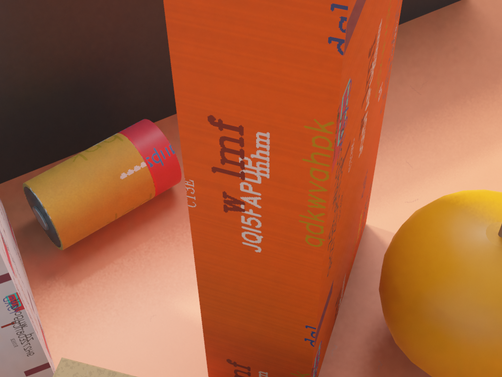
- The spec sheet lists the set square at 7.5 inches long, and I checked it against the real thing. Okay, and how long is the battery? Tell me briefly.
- Probably 2.5 inches.
